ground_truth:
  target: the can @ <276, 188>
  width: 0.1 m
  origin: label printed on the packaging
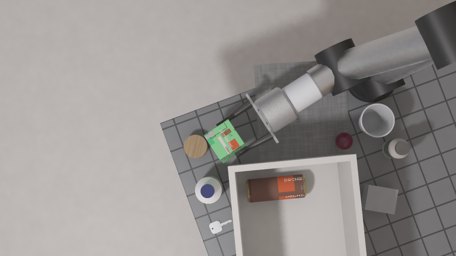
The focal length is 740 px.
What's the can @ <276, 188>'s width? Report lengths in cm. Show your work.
True size = 10.0 cm, as given
Answer: 10.0 cm
